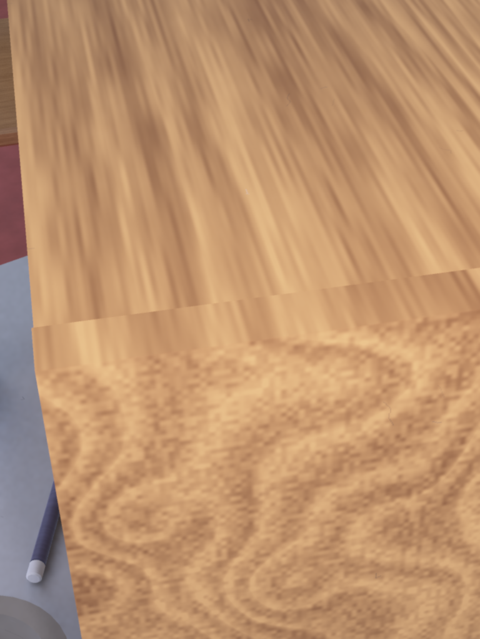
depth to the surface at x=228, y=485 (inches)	12.7
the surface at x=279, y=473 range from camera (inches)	12.8
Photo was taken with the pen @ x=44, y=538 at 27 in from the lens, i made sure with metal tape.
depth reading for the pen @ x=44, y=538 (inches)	27
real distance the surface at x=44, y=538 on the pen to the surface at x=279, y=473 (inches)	15.6
